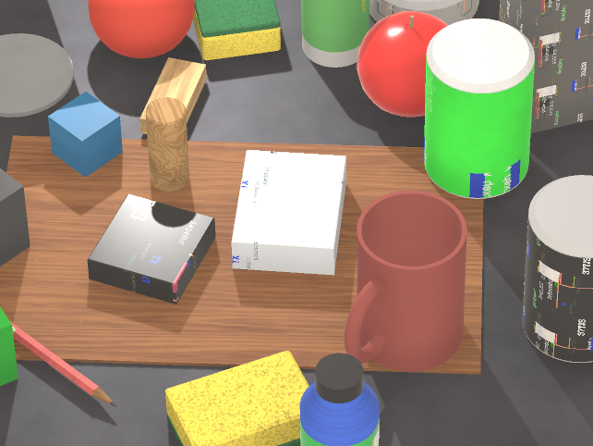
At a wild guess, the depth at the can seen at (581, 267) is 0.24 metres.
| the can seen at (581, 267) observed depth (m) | 1.93 |
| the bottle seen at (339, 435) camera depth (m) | 1.86 |
